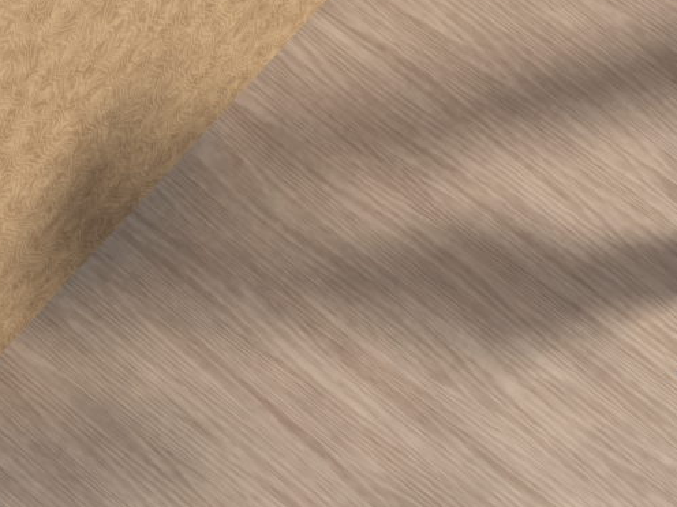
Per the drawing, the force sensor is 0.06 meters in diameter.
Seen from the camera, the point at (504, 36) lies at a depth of 1.79 meters.
